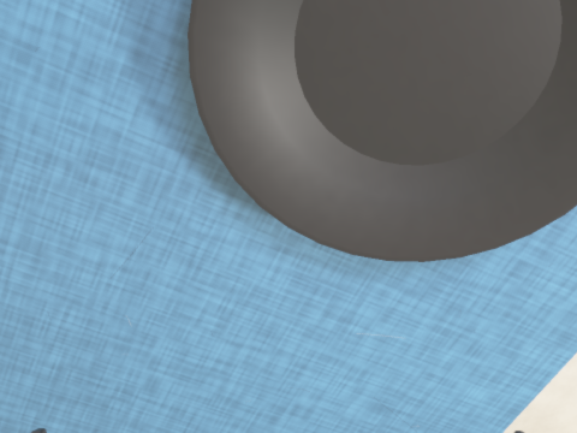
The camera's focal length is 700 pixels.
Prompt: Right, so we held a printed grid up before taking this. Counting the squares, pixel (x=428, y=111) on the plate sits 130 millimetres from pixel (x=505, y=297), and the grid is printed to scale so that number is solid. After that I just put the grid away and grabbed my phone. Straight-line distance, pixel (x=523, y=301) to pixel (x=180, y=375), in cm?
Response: I get 21 cm.

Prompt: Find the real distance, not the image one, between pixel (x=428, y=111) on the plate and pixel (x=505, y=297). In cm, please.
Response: It's 13 cm, as stated.

